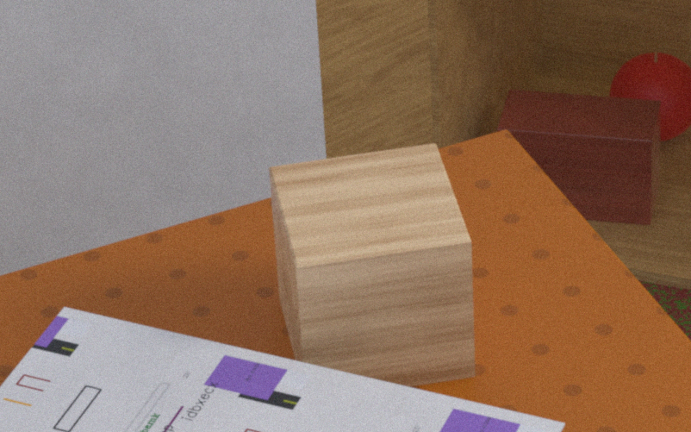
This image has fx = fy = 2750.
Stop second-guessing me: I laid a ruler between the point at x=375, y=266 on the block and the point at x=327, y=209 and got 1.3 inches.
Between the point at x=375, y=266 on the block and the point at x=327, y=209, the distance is 1.3 inches.
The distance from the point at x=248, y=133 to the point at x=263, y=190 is 1.5 inches.
